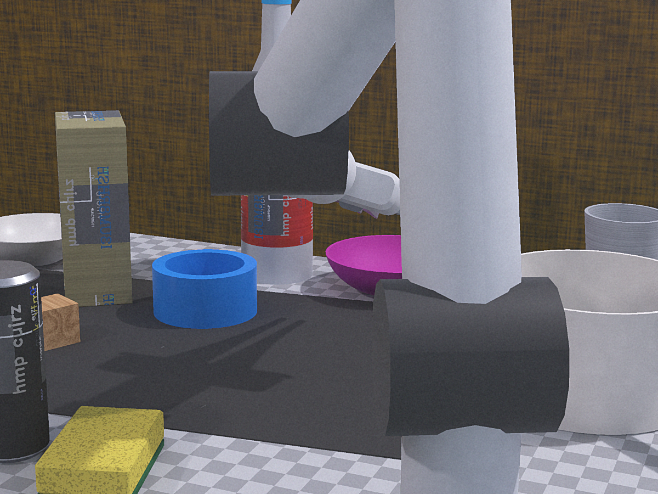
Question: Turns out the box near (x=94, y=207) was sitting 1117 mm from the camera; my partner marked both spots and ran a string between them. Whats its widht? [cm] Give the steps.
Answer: Depth = 111.7 cm (from the question)
Endpoints: (60, 210), (128, 206)
Span in pixels = sqrt((128 - 60)^2 + (210 - 206)^2) = 68 px
Focal length: about 1170 px
True span = depth * span in pixels / focal length = 111.7 * 68 / 1170 = 6.5 cm
